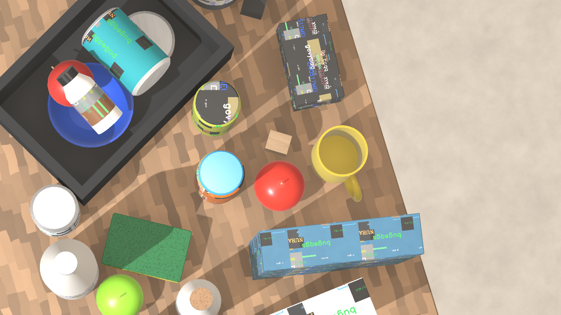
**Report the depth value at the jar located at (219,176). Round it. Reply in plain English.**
I'd say 10 ft.

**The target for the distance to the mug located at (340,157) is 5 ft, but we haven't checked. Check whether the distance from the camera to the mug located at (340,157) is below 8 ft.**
no

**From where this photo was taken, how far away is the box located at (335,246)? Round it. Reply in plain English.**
9 ft or so.

